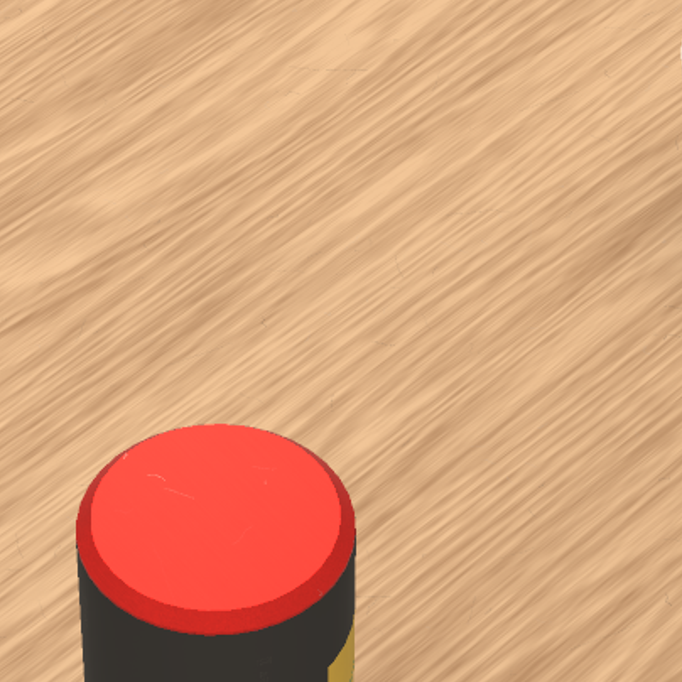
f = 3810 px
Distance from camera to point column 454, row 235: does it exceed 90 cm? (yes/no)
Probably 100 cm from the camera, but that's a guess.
Yes.

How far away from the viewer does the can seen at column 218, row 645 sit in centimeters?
98.6 cm.

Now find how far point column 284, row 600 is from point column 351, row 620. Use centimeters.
4.2 cm.

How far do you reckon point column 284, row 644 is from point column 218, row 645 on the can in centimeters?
1.8 cm.

